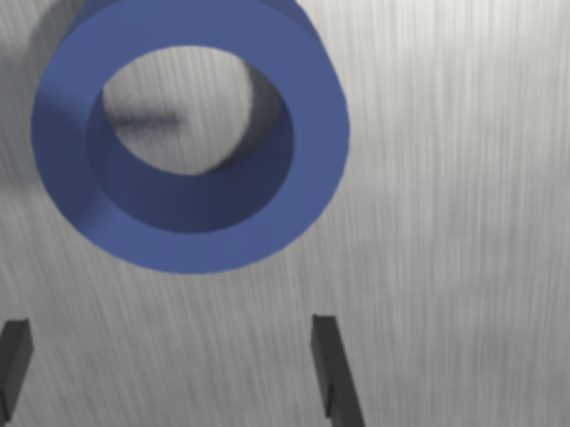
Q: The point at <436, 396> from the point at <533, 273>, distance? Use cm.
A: 9.1 centimeters
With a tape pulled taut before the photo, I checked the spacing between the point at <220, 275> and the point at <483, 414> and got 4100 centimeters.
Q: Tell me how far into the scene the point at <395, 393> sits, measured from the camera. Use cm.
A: 39.4 centimeters
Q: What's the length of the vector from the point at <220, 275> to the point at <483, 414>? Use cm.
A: 4100 centimeters can't be right. It looks like about 17.6 centimeters.
